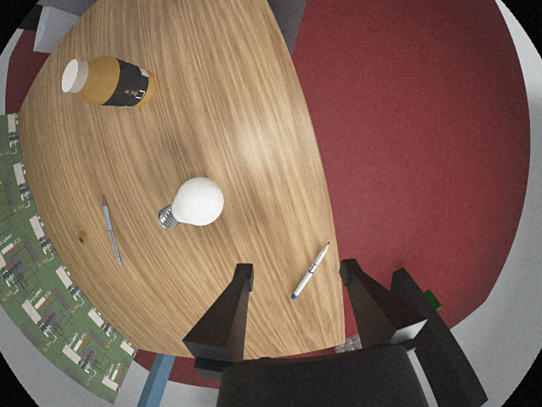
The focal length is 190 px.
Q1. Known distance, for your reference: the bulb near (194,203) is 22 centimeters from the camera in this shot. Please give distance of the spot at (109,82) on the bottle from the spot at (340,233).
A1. 175.9 centimeters

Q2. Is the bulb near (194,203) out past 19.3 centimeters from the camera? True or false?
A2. true

